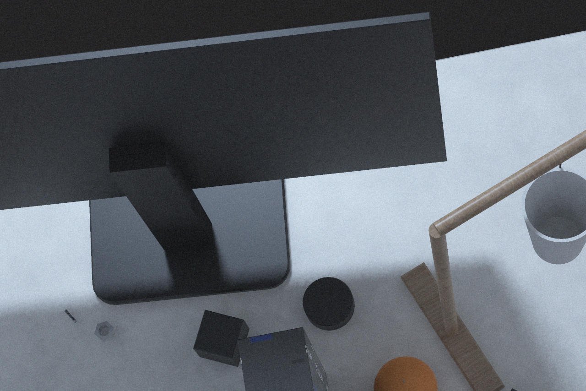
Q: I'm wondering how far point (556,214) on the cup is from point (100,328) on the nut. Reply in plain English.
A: Between point (100,328) on the nut and point (556,214) on the cup, the distance is 1.8 ft.
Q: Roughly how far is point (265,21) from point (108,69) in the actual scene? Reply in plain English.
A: In the real scene, point (265,21) and point (108,69) are separated by 2.8 ft, point to point.
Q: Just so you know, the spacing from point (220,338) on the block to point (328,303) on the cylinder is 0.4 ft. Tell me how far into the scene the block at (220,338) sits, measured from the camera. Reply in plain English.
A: The range from the camera to the block at (220,338) is 6 ft.
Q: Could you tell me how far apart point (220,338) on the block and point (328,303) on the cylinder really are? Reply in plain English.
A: The Euclidean distance from point (220,338) on the block to point (328,303) on the cylinder measures 0.4 ft.
